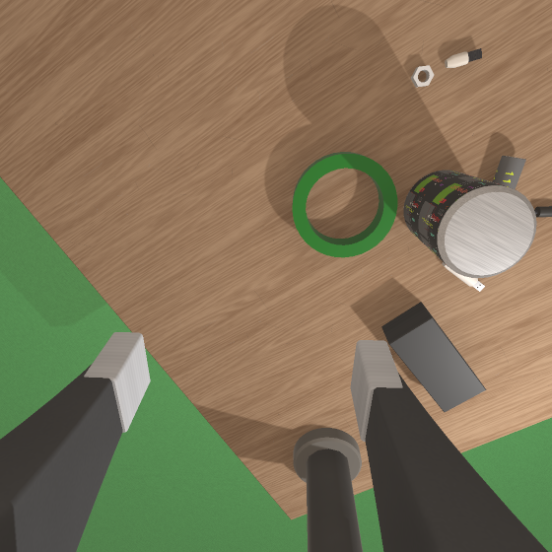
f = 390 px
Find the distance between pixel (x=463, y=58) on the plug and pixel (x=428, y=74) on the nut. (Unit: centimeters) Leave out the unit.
3
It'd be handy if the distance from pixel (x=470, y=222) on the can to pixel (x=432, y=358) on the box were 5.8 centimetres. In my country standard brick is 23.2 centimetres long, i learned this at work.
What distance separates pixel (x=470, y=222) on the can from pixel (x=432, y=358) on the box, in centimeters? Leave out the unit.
18.3
